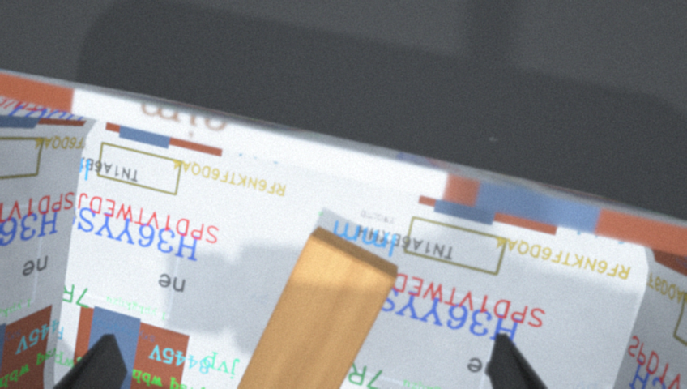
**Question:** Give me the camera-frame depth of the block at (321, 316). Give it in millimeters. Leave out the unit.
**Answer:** 134

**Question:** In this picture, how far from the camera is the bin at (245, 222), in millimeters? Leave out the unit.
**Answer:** 151

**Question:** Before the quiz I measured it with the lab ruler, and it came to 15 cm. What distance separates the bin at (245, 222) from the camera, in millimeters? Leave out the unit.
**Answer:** 150

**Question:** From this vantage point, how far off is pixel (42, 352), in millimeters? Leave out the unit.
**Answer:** 159

